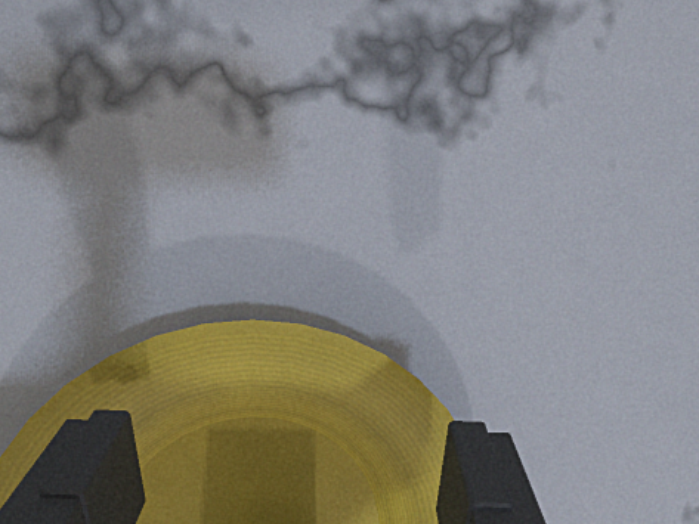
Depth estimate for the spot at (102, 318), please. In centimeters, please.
Around 14.2 cm
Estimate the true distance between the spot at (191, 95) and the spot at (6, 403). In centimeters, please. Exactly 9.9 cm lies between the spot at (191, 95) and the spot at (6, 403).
9.9 cm
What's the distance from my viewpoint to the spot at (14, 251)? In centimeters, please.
Around 13.6 cm
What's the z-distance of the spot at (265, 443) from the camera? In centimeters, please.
Around 14.9 cm
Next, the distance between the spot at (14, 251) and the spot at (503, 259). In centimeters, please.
Around 14 cm
